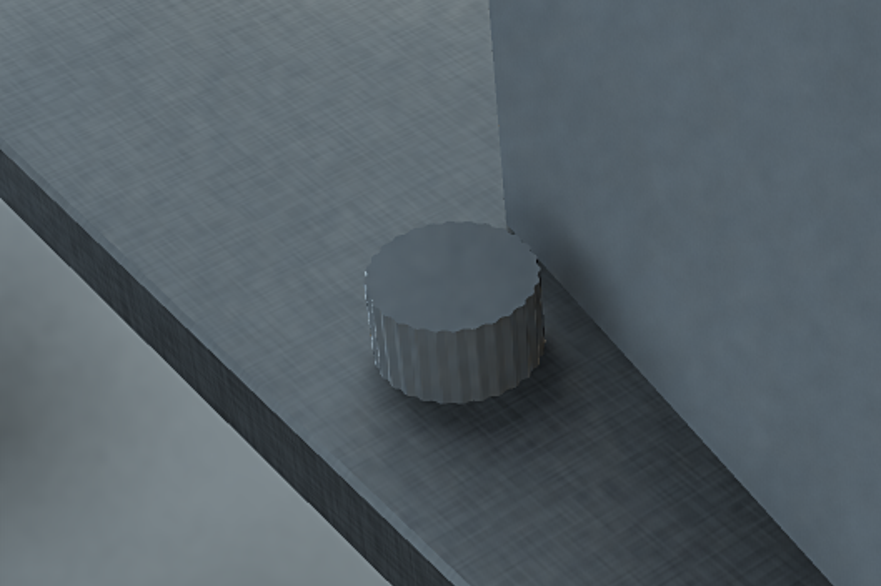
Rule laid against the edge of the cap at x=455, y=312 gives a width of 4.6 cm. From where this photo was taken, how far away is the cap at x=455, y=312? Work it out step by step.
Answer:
Real span ≈ 4.6 cm (as stated)
Endpoints: (370, 324), (542, 301)
Span in the image = √((542 − 370)² + (324 − 301)²) = 174 px
Focal length ≈ 2210 px
Distance from the camera = focal length × real span ÷ span in the image = 2210 × 4.6 ÷ 174 = 58.4 cm
